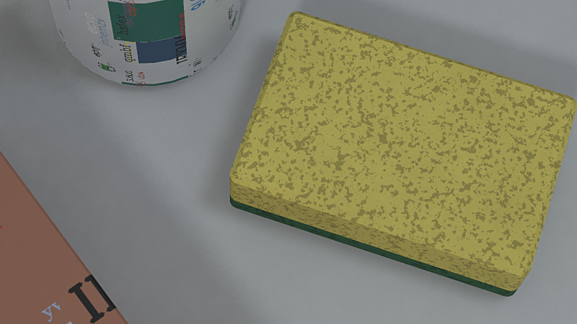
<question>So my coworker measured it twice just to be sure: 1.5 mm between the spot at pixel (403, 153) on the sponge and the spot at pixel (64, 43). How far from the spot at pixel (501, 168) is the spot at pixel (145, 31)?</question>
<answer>approximately 122 mm</answer>
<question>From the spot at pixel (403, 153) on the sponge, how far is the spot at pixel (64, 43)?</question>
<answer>It looks closer to 125 mm, so I'd double-check that 1.5 mm.</answer>
